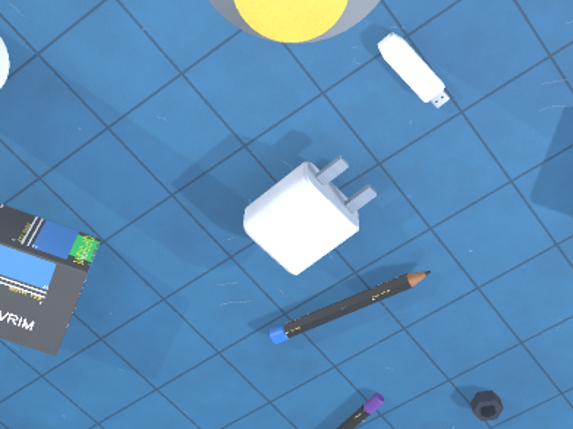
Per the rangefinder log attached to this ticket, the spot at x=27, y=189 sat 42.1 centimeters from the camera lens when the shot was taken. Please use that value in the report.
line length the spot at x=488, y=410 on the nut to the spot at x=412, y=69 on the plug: 23.2 centimeters
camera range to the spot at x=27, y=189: 42.1 centimeters
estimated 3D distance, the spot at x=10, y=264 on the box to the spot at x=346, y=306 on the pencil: 18 centimeters
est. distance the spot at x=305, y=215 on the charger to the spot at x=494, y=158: 10.2 centimeters
